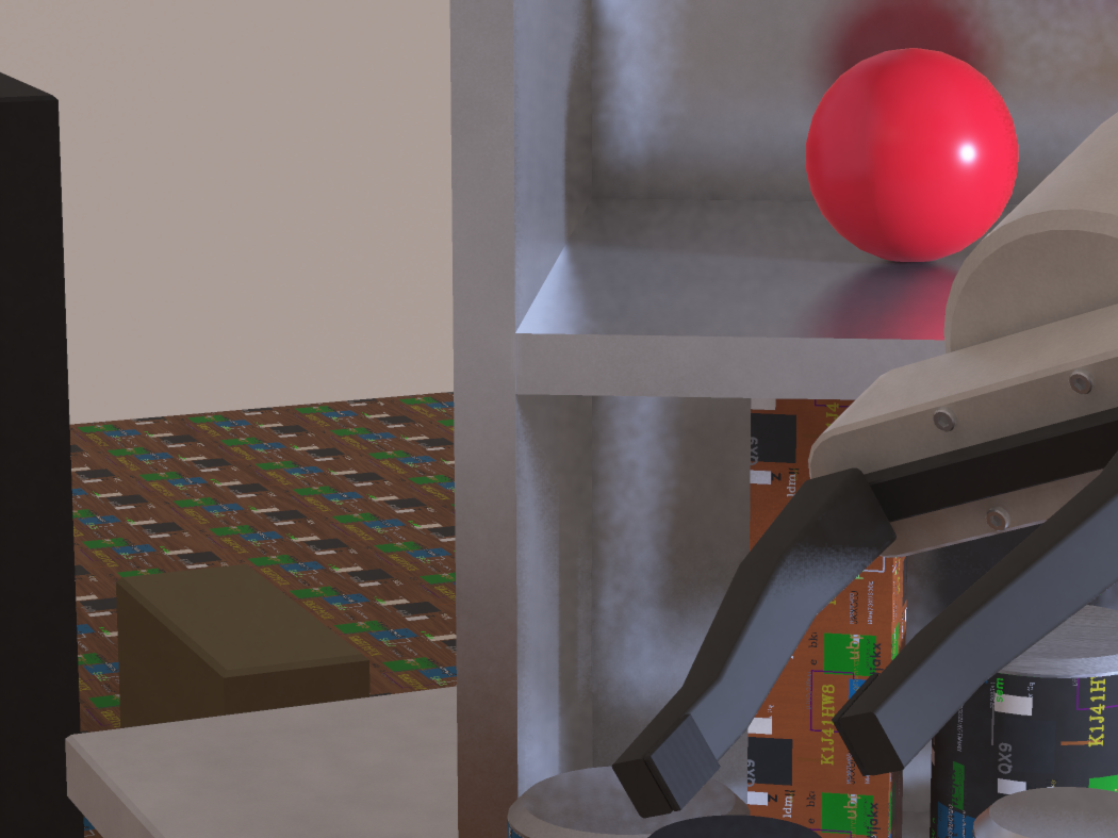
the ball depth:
100.7 centimetres
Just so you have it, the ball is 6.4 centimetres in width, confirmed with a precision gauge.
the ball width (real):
6.4 centimetres
